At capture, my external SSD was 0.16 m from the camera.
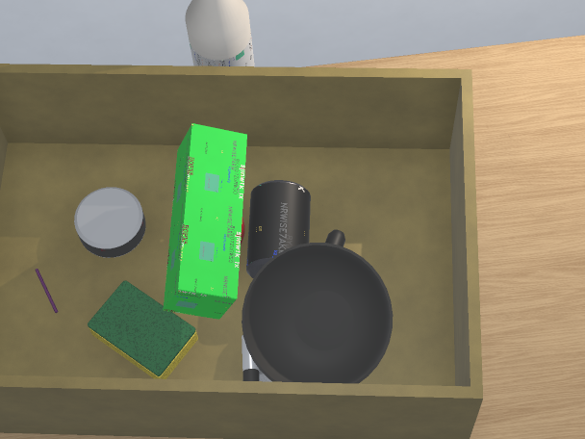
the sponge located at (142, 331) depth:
1.4 m
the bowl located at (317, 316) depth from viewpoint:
1.4 m
